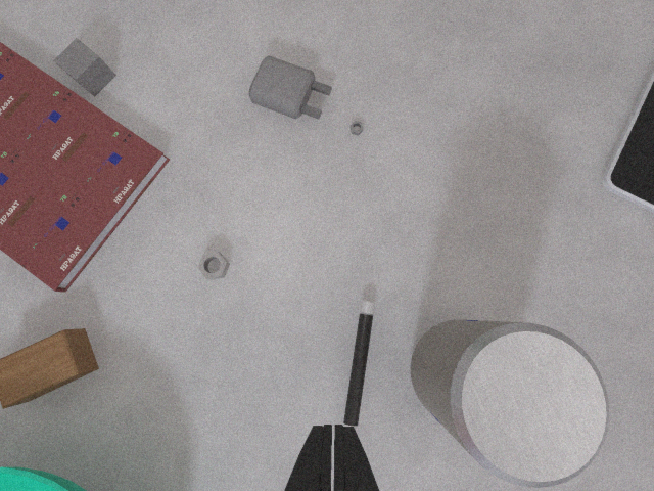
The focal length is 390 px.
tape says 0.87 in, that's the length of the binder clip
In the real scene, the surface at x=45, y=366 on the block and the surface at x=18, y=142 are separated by 7 in, point to point.
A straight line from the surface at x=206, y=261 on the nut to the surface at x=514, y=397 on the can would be 9 in long.
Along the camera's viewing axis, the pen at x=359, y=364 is 11 in out.
